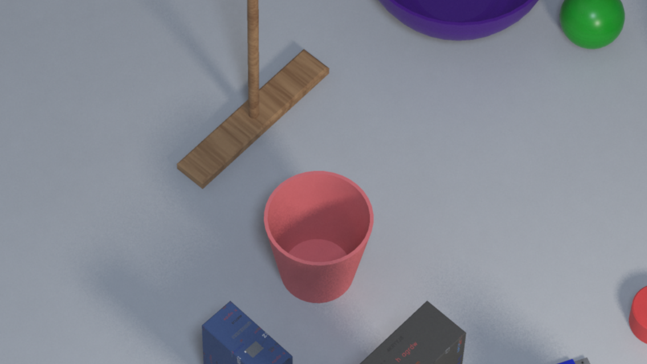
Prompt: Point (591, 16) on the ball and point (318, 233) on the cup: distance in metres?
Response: 0.31 meters.

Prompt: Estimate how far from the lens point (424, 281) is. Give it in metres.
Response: 2.32 meters.

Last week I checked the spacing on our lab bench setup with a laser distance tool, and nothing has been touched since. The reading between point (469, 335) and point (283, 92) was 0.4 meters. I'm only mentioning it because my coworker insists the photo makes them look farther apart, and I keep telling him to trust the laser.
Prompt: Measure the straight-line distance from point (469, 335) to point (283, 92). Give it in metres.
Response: 0.4 meters.

